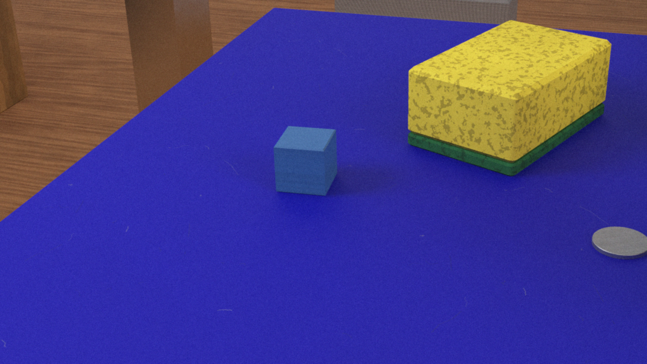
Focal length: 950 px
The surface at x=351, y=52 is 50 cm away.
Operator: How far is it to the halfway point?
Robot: 25 cm
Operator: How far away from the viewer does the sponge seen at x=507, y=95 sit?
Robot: roughly 35.5 cm
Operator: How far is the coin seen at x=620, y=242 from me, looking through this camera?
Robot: roughly 31.9 cm
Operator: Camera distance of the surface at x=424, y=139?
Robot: roughly 39 cm
